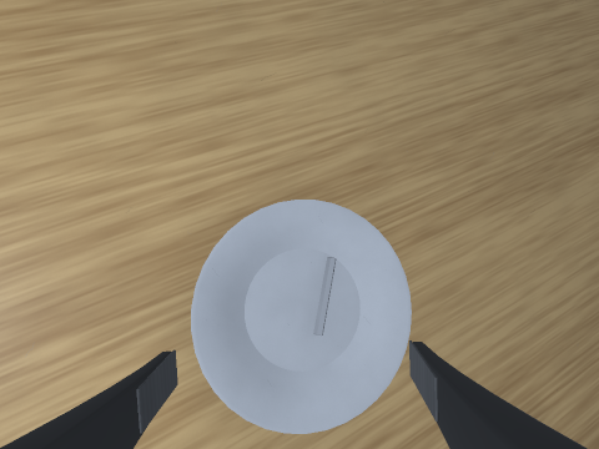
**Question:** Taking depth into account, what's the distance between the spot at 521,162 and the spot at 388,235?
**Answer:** Looks like 17.2 centimetres.

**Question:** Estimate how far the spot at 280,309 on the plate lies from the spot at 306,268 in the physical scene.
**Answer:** approx 3.6 centimetres

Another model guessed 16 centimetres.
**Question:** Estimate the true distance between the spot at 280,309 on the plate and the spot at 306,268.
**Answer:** I get 3.6 centimetres.

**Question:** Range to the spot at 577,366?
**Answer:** I'd estimate 31.1 centimetres.

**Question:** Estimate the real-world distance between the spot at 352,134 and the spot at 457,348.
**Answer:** It comes to 20.6 centimetres.

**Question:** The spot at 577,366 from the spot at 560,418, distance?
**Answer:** Straight line: 5.1 centimetres.

